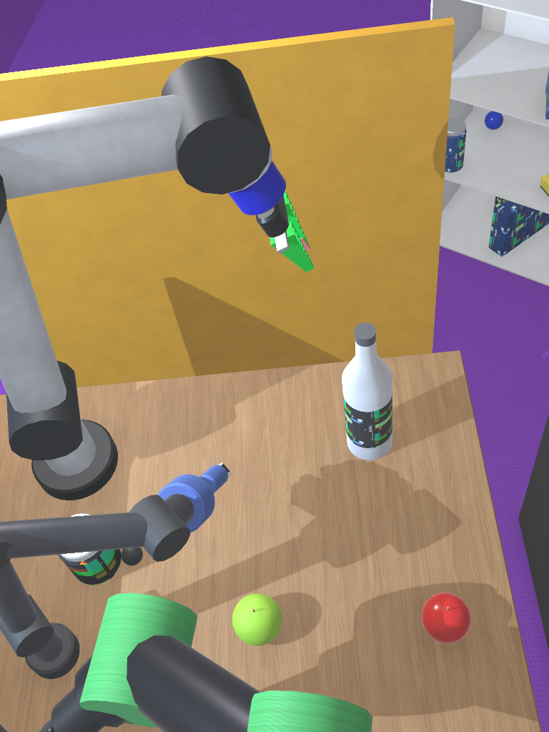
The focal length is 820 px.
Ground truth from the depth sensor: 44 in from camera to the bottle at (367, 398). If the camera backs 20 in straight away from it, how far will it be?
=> 64 in
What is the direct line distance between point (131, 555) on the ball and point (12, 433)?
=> ~9.5 in
